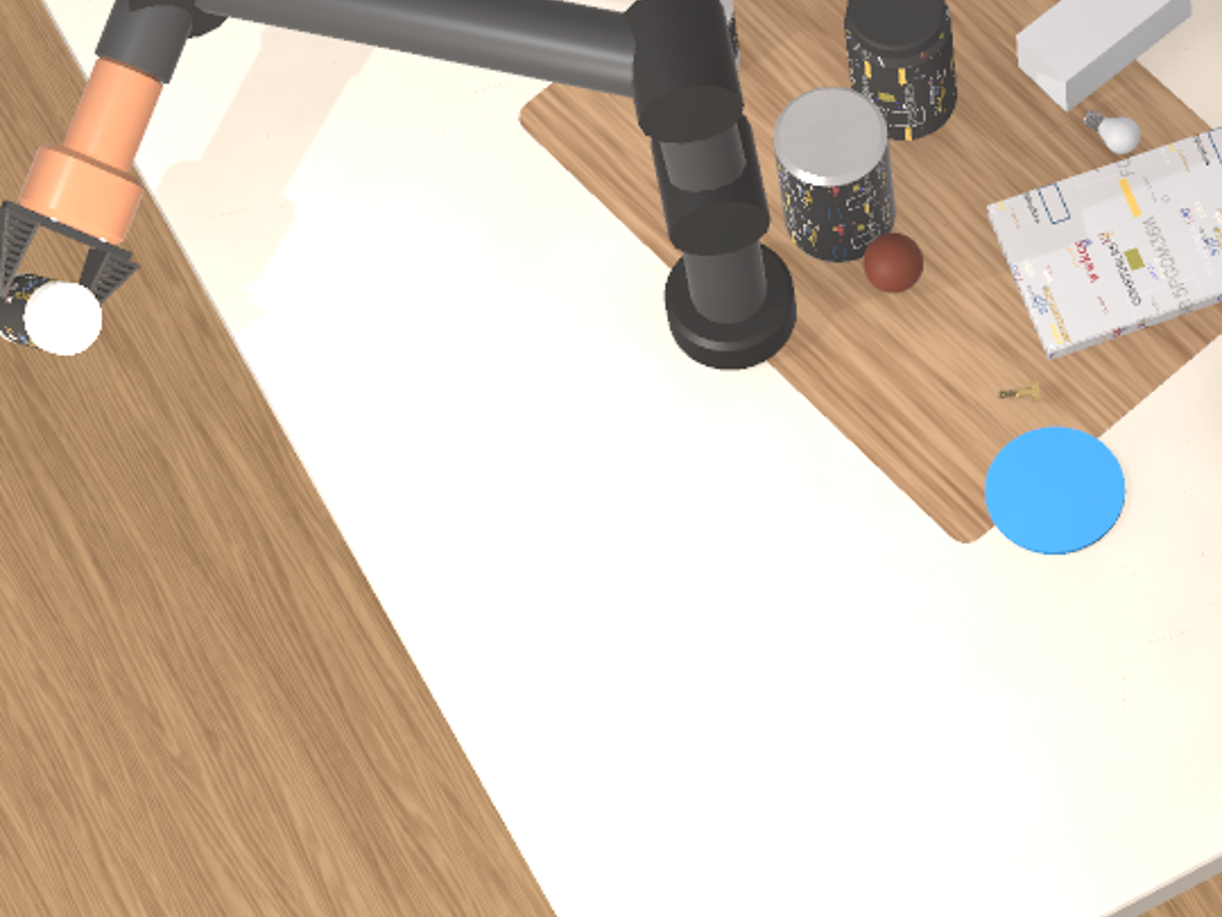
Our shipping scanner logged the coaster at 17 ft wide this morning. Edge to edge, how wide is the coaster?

About 0.3 ft, going by the photo. Is 17 ft a typo?

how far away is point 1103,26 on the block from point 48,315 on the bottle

about 2.4 ft

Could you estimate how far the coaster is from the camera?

about 11.6 ft

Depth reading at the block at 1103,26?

about 11.9 ft

